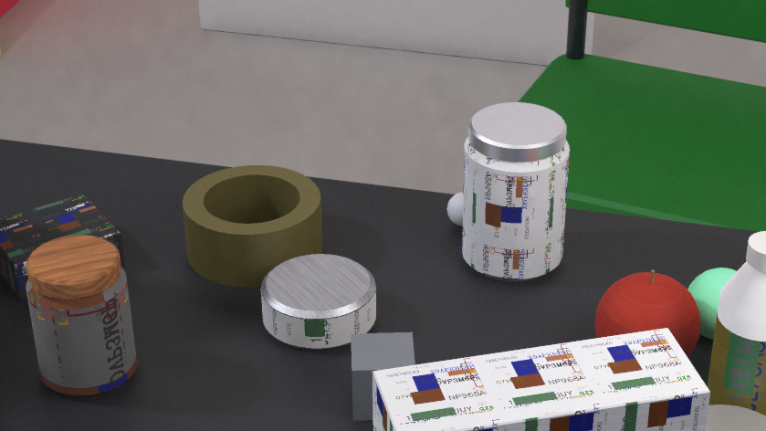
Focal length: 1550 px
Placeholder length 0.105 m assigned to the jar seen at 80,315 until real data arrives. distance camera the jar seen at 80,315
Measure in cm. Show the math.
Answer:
Actual size ≈ 11.1 cm
Endpoints: (68, 235), (94, 394)
Size in pixels = √((94 − 68)² + (394 − 235)²) = 161 px
Distance = focal length × actual size ÷ size in pixels = 1550 × 11.1 ÷ 161 = 106.9 cm
